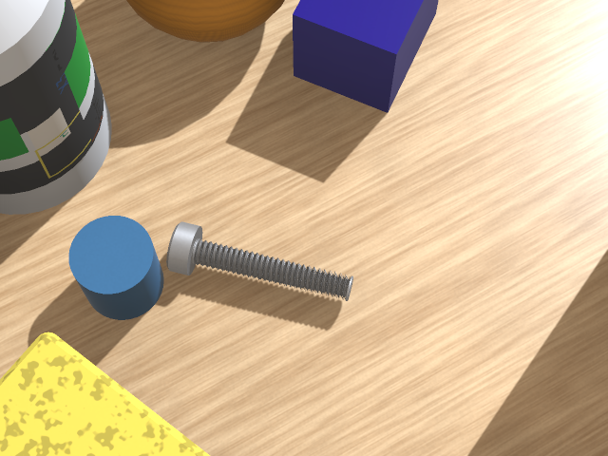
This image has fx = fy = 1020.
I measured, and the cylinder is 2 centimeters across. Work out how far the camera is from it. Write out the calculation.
Physical size ≈ 2.0 cm (from the question)
Endpoints: (80, 286), (154, 249)
Size in the image = √((154 - 80)² + (286 - 249)²) = 83 px
Distance = focal length · physical size / size in the image = 1020 · 2.0 / 83 = 24.6 cm
